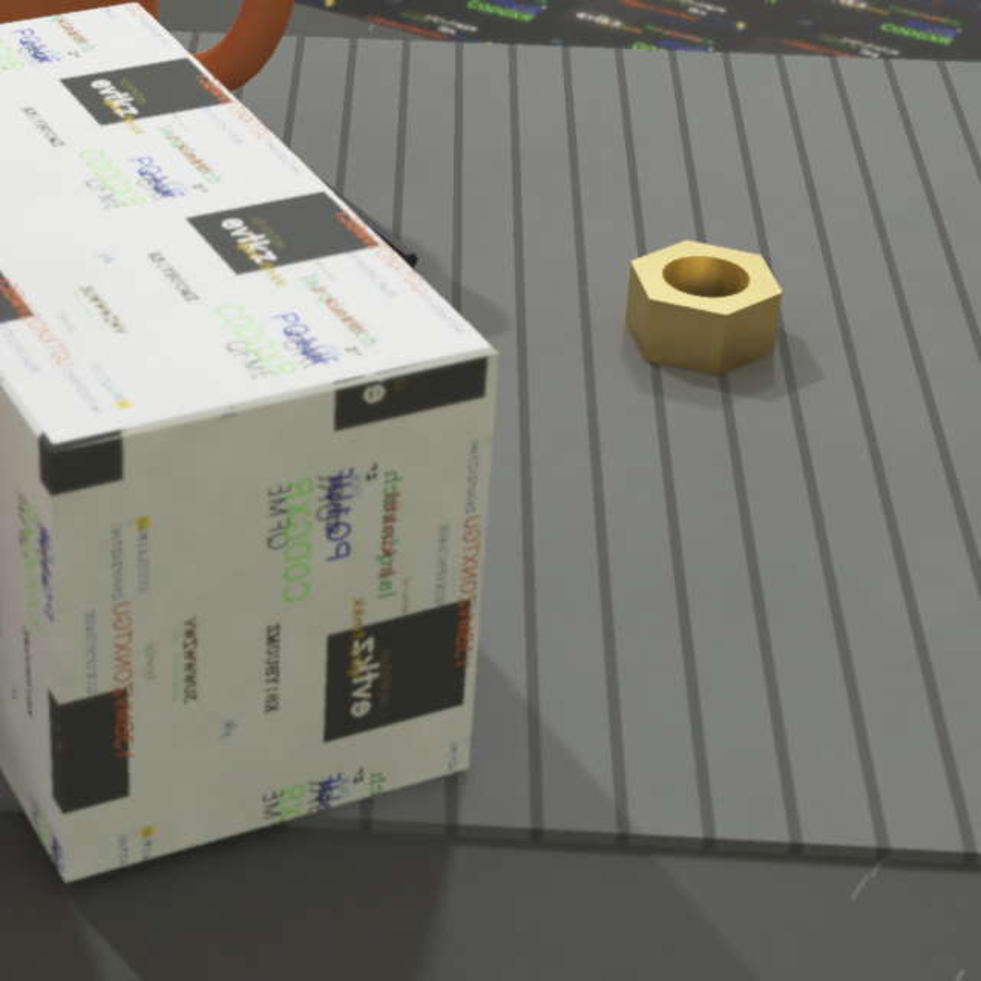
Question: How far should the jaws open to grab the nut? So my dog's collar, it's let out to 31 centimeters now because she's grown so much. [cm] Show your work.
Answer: Depth: about 49.7 cm
Opposite edges: (629, 293), (778, 323)
Size in pixels = sqrt((778 - 629)^2 + (323 - 293)^2) = 152 px
Focal length: about 2610 px
Real size = depth * size in pixels / focal length = 49.7 * 152 / 2610 = 2.9 cm
